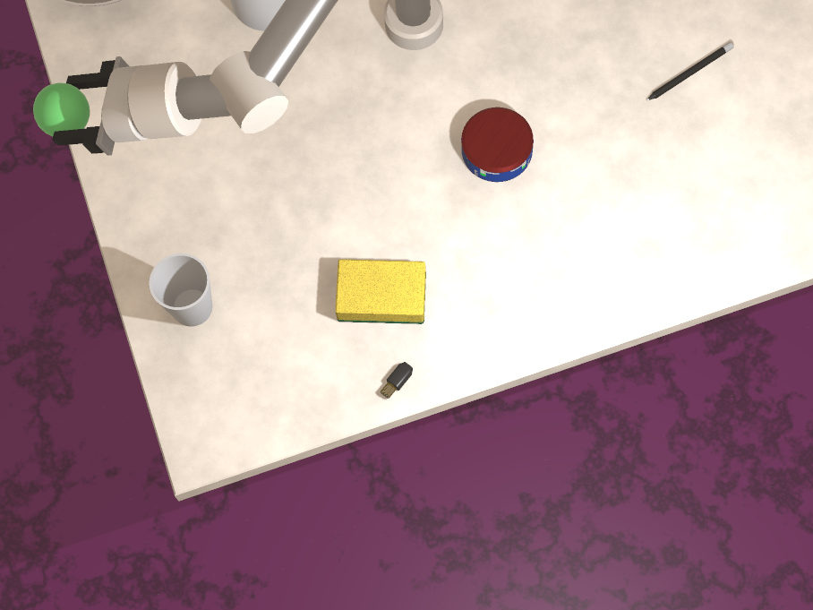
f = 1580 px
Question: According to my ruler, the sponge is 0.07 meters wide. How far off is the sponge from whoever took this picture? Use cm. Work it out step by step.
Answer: Physical size = 7.0 cm (your figure)
Opposite edges: (379, 322), (381, 261)
Size in the image = sqrt((381 - 379)^2 + (322 - 261)^2) = 61 px
Distance from the camera = focal length * physical size / size in the image = 1580 * 7.0 / 61 = 181.3 cm
